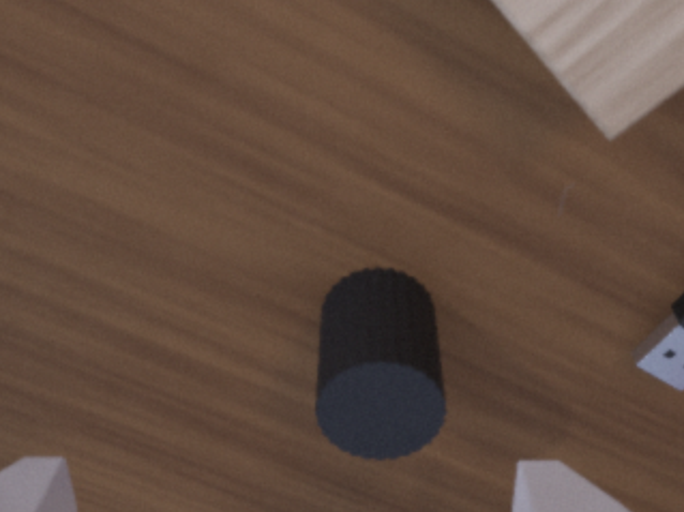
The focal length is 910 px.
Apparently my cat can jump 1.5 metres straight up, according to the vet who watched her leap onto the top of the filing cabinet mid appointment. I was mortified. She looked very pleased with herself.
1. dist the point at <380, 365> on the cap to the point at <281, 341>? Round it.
about 0.04 metres
